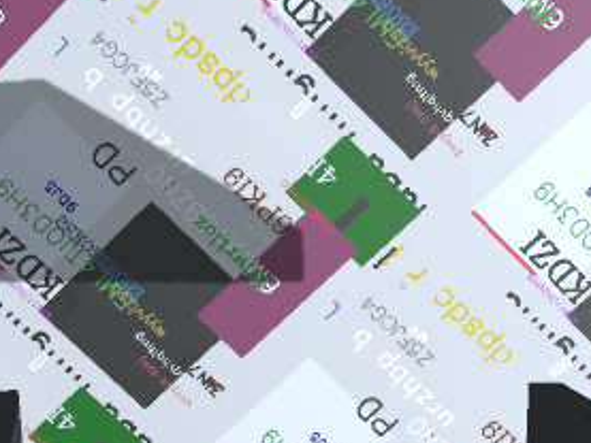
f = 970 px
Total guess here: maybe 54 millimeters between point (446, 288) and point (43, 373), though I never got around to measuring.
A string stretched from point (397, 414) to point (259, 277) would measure 36 millimeters.
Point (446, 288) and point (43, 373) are 74 millimeters apart.
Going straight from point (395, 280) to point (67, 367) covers 62 millimeters.
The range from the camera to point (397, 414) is 182 millimeters.
